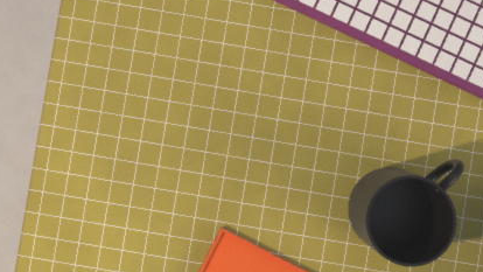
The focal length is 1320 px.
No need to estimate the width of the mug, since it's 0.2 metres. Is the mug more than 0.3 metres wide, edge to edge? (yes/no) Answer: no
